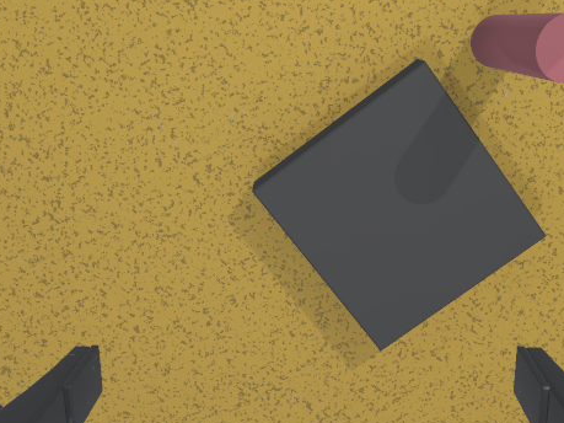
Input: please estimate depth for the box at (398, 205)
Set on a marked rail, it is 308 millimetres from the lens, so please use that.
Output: 308 millimetres
